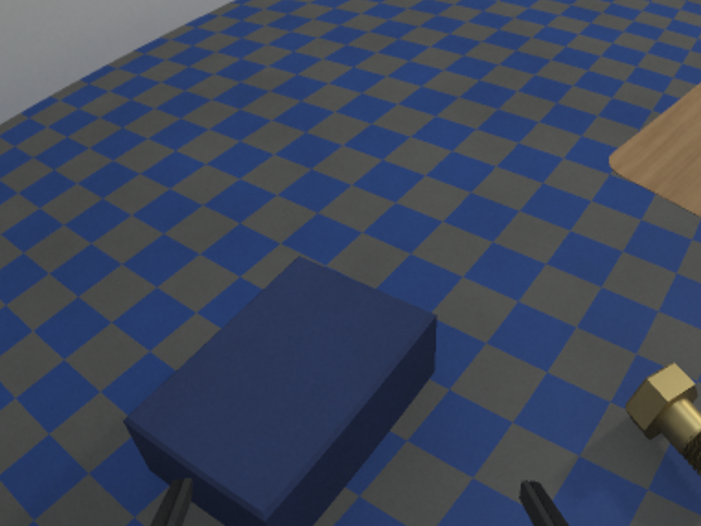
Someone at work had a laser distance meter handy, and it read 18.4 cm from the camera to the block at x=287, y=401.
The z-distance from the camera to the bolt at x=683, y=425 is 18.3 cm.
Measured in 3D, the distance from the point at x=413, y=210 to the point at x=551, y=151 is 8.1 cm.
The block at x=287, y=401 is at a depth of 18.4 cm.
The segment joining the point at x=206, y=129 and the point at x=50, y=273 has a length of 12.1 cm.
